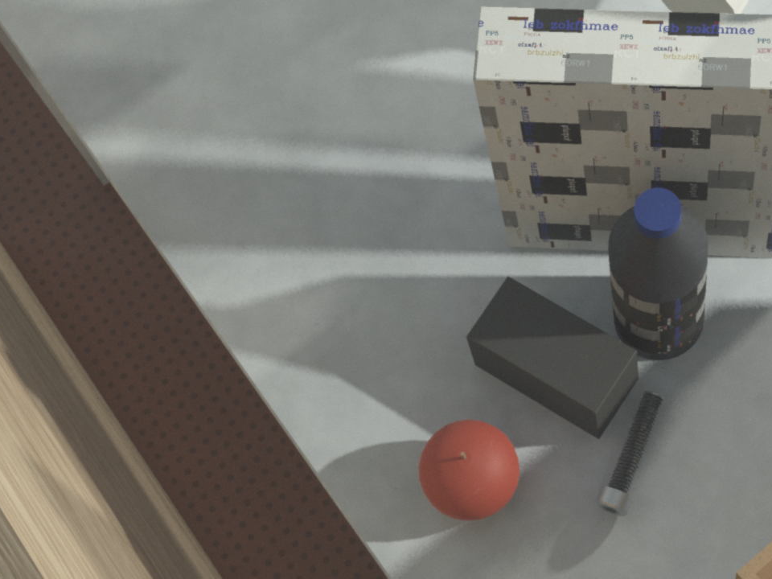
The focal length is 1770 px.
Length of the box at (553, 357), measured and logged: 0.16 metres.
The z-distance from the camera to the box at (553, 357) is 1.66 metres.
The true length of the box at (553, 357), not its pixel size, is 0.16 metres.
